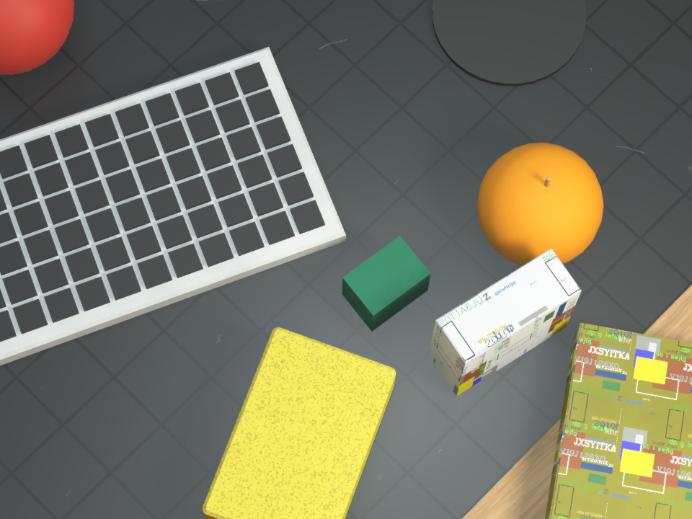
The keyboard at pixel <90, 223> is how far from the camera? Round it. 112 cm.
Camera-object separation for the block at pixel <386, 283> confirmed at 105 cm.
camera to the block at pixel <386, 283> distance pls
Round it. 105 cm.
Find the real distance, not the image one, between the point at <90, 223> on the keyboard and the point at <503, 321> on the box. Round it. 24 cm.
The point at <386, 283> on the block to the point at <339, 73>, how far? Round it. 15 cm.
